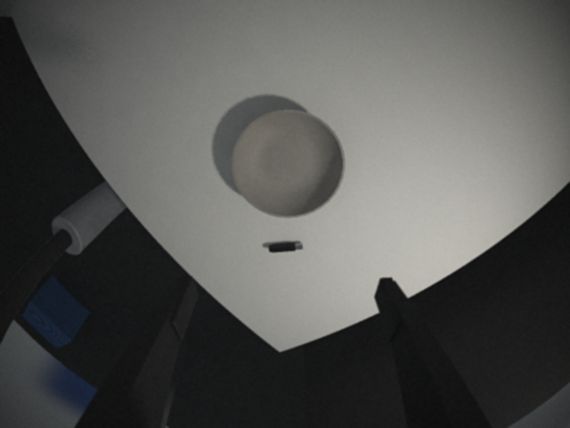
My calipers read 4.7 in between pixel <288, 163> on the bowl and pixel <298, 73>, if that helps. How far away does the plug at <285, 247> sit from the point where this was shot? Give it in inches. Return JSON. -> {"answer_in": 15.2}
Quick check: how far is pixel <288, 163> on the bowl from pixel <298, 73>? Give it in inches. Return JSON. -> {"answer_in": 4.7}
